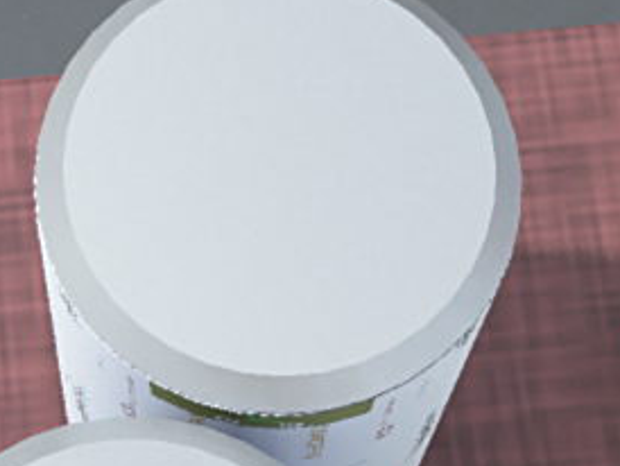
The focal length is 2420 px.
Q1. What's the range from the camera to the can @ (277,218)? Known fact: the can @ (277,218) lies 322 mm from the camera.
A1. 322 mm

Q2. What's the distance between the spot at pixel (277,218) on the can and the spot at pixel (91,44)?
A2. roughly 36 mm

